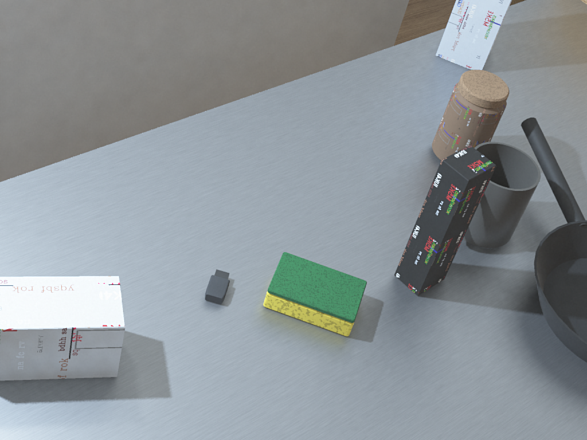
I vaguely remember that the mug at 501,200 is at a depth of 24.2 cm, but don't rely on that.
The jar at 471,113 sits 135.2 cm from the camera.
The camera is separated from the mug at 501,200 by 126.4 cm.
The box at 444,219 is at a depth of 115.5 cm.
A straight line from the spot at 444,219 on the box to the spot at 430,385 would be 17.9 cm long.
